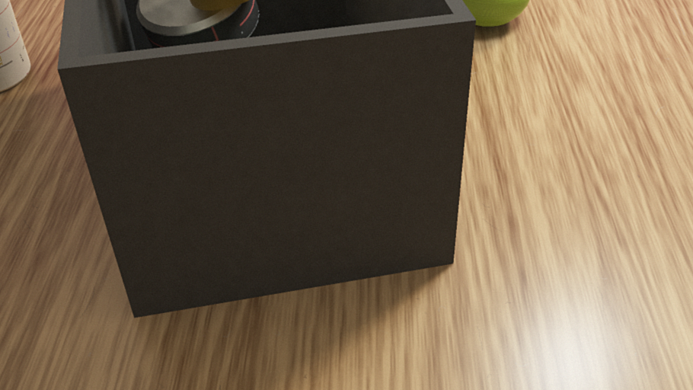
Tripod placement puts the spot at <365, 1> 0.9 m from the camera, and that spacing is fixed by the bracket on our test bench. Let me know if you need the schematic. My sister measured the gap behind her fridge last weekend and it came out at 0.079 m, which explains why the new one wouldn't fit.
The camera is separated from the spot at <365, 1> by 0.9 m.
